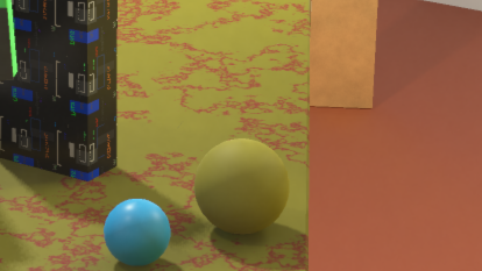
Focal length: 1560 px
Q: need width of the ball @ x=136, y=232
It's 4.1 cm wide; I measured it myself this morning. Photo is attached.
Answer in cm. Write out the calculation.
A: True size = 4.1 cm (as stated)
No estimate is needed, so the answer is 4.1 cm.
